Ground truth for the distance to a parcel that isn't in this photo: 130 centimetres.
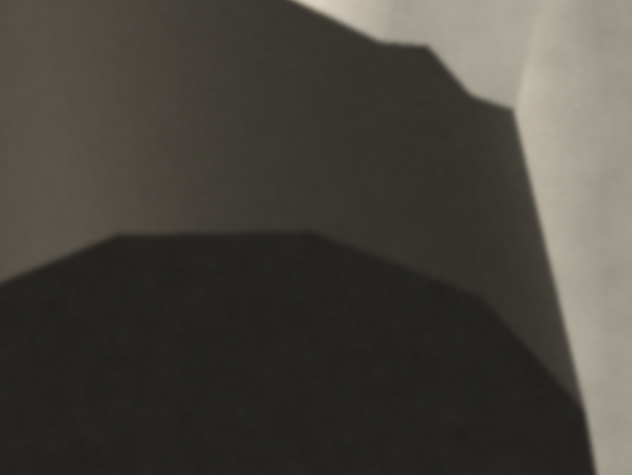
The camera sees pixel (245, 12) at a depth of 44 centimetres.
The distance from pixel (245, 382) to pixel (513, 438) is 3 centimetres.
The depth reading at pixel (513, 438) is 42 centimetres.
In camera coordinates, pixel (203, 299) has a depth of 40 centimetres.
